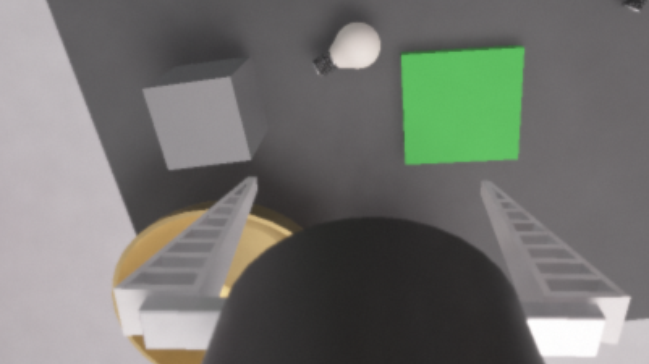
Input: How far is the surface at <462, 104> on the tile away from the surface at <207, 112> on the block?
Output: Roughly 5.8 in.
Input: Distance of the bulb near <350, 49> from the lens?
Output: About 10.6 in from the camera.
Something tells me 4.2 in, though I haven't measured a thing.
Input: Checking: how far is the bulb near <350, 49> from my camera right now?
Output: The camera is 10.6 in from the bulb near <350, 49>.
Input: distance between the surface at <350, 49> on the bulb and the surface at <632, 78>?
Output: 6.8 in
